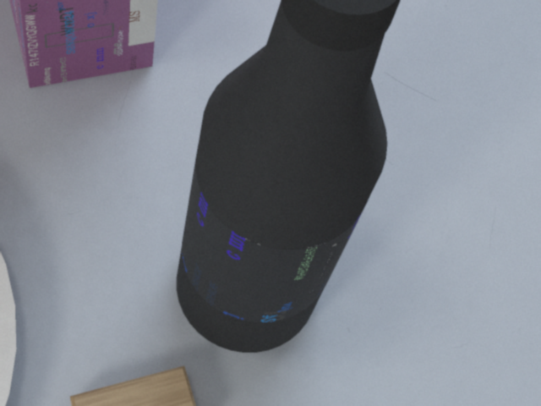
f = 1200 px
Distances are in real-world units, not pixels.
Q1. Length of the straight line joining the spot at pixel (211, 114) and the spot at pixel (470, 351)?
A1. approximately 19cm

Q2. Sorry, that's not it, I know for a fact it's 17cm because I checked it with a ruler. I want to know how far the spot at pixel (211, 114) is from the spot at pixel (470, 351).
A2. 17cm

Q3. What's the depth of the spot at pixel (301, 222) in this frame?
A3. approximately 33cm

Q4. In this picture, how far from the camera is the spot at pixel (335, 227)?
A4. approximately 34cm

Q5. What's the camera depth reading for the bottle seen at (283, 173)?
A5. approximately 31cm

